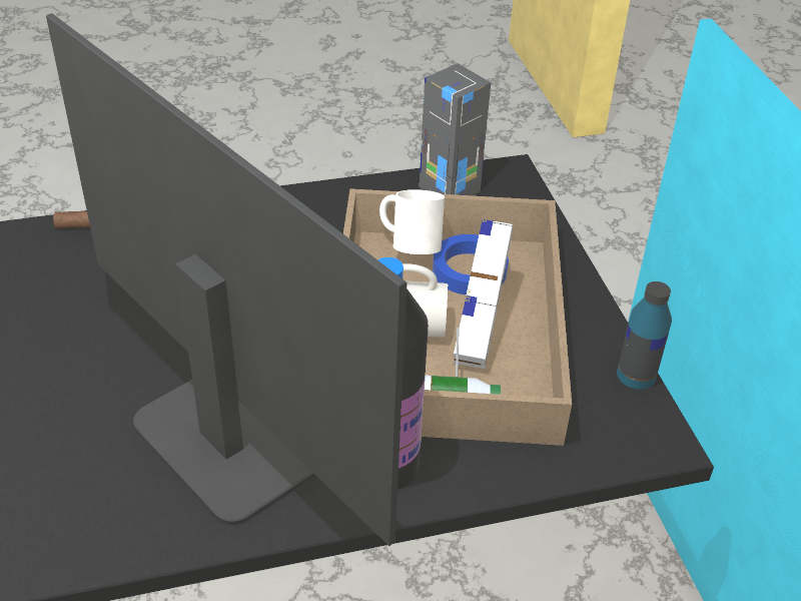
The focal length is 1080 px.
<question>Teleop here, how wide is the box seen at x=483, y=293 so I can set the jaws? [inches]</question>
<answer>1.7 in</answer>
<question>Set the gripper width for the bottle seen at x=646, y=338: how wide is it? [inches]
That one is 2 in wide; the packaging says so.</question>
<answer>2 in</answer>
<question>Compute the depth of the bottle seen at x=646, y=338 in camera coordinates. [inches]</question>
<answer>53.4 in</answer>
